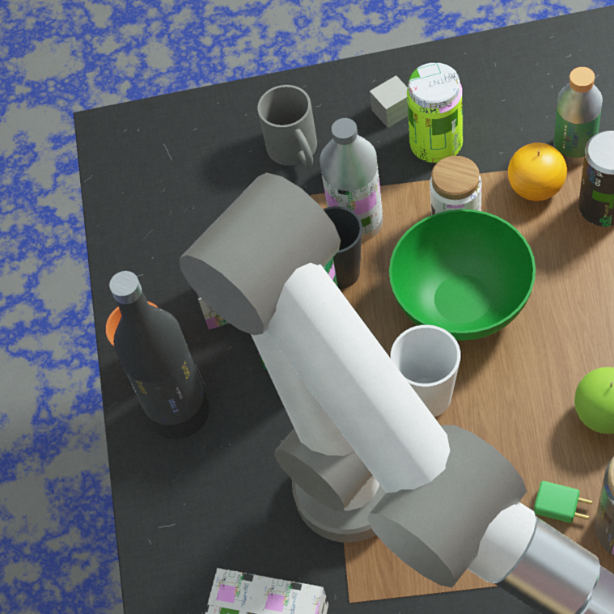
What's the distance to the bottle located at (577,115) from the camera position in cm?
169.5 centimeters
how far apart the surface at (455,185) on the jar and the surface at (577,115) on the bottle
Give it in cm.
18.5 centimeters
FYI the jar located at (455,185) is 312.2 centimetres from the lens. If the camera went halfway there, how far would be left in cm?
156.1 centimeters
